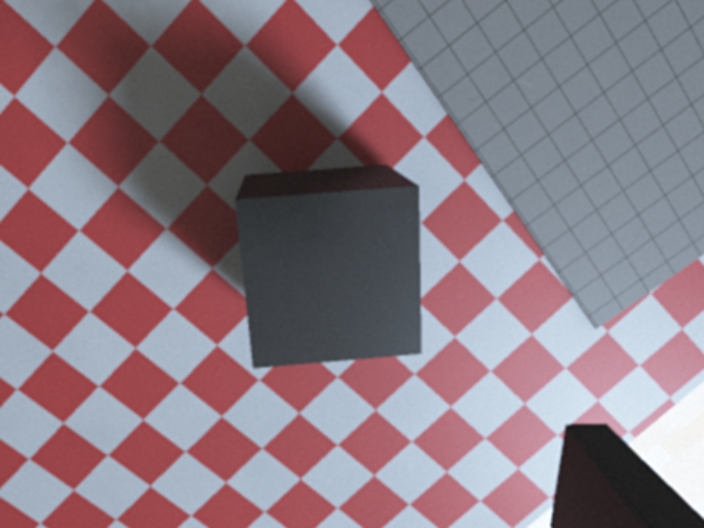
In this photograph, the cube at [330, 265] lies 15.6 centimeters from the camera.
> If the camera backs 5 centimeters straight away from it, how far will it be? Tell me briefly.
Going by the figure you gave, it's 20.6 centimeters.
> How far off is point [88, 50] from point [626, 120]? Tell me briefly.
The 3D distance between point [626, 120] and point [88, 50] comes to 17.6 centimeters.
